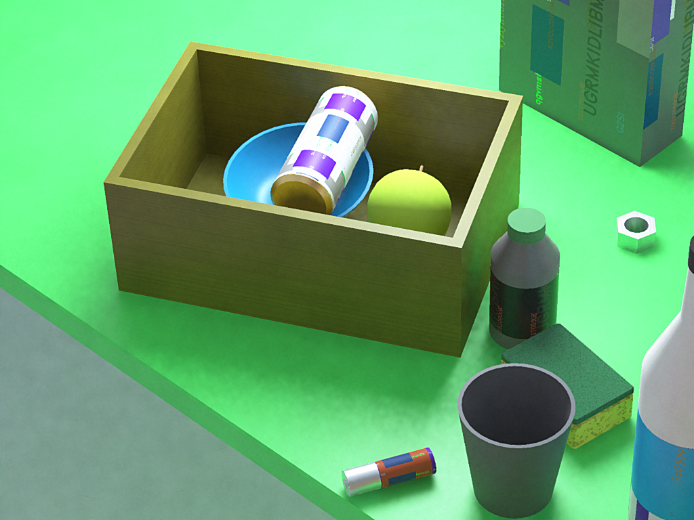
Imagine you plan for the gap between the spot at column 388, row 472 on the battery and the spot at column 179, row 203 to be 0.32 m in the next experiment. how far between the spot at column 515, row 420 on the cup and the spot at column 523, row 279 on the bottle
roughly 0.12 m
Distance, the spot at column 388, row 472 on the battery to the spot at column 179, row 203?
roughly 0.28 m
